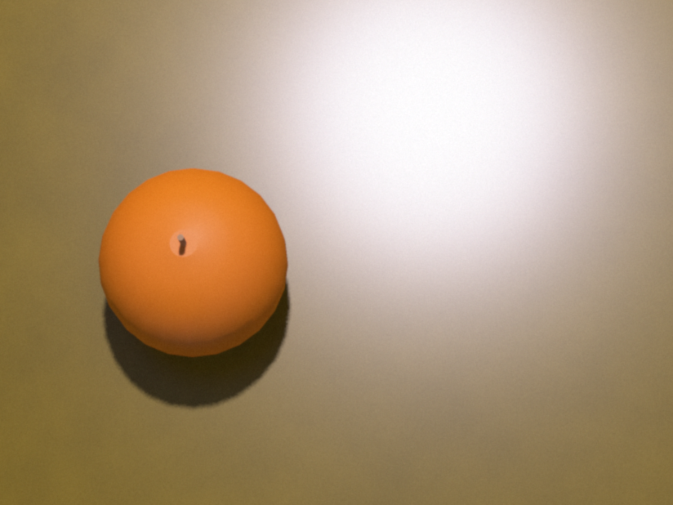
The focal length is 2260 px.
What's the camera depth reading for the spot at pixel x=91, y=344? 94.2 cm.
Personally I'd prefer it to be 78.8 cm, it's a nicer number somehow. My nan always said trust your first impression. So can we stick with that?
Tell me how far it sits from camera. 94.2 cm.
